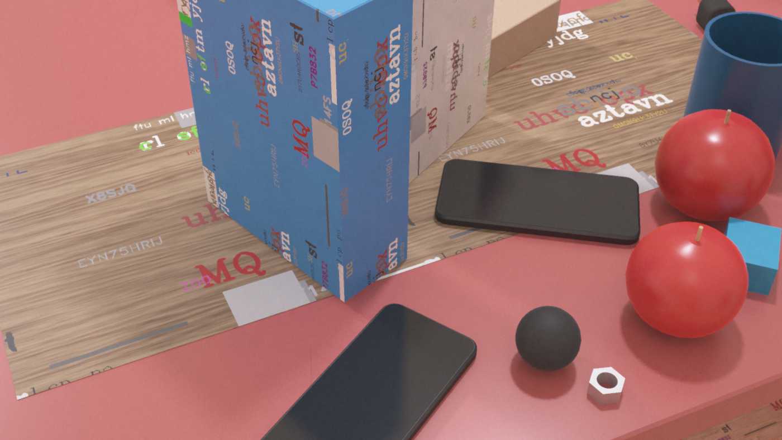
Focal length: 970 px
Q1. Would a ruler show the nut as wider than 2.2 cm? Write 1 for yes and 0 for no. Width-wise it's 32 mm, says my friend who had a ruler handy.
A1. 1

